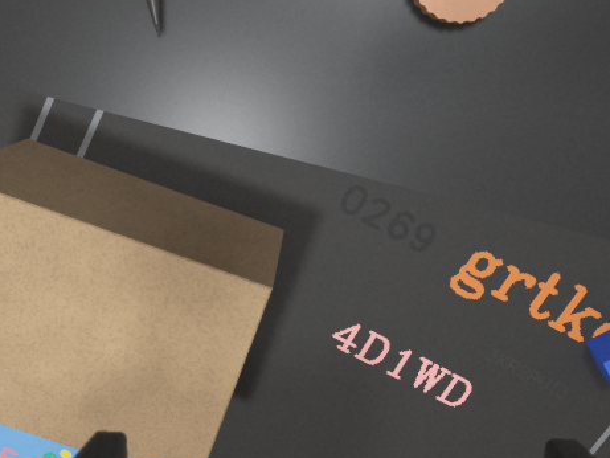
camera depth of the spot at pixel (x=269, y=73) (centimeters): 35
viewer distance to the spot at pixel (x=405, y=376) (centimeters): 40
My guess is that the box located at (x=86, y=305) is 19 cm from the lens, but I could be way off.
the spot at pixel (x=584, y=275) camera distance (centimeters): 38
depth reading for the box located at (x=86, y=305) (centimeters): 29
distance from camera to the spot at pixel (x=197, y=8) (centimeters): 34
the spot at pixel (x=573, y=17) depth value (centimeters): 34
